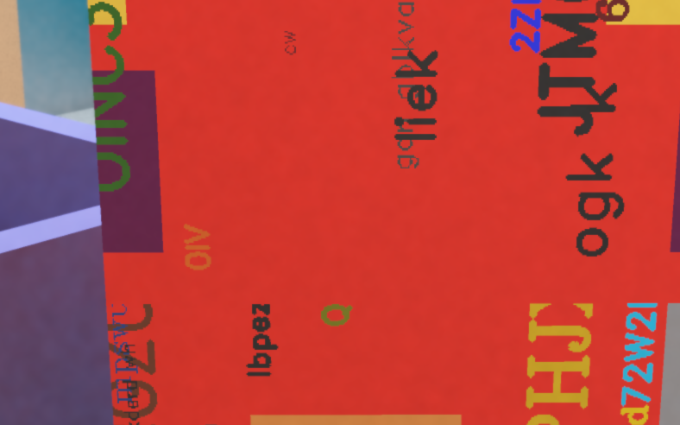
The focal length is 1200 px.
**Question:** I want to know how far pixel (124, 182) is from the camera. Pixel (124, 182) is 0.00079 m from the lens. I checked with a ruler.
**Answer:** 0.00079 m can't be right. It looks like about 0.203 m.

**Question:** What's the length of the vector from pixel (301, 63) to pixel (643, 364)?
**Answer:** 0.08 m

